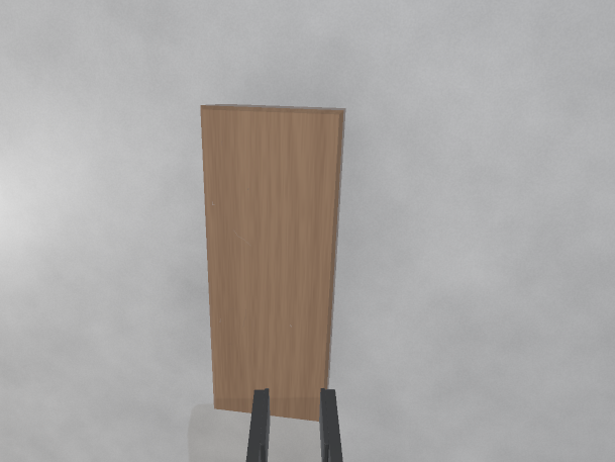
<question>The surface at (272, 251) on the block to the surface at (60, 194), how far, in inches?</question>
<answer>4.6in</answer>
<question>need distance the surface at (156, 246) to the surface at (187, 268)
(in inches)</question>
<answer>0.7in</answer>
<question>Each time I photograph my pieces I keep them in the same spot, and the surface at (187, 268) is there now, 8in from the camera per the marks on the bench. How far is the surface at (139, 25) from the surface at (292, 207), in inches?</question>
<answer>4in</answer>
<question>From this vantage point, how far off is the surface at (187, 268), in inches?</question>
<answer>8in</answer>
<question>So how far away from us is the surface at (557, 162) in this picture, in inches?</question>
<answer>6.6in</answer>
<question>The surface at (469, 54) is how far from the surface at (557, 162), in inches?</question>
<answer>2.3in</answer>
